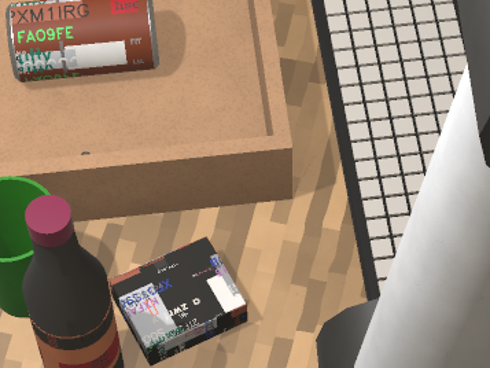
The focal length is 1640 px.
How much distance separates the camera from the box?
1.27 meters

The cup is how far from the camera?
1.28 meters

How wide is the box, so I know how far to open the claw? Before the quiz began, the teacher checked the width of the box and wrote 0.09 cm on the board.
That 0.09 cm doesn't fit this picture. I'd estimate 0.09 meters.

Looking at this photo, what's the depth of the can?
1.35 meters

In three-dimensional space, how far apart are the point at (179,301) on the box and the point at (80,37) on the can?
0.25 meters

